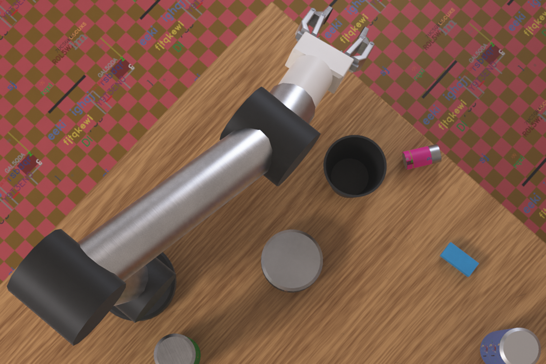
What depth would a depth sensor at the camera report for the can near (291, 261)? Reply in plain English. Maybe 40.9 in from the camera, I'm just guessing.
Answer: 60.4 in from the camera.
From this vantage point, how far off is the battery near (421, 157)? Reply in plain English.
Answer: 61.8 in.
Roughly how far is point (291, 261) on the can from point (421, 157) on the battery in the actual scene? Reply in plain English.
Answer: I'd say 9.2 in.
